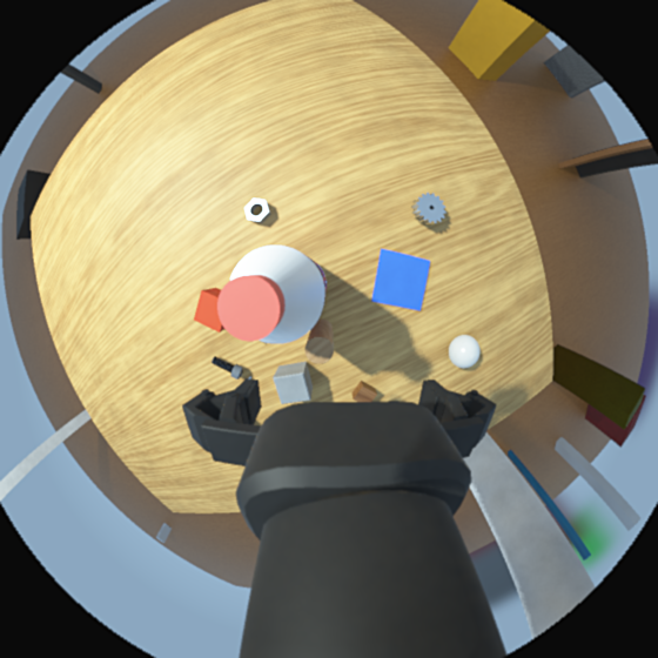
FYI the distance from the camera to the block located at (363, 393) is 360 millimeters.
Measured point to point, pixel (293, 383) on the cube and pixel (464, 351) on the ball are 266 millimeters apart.
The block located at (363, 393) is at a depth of 360 millimeters.
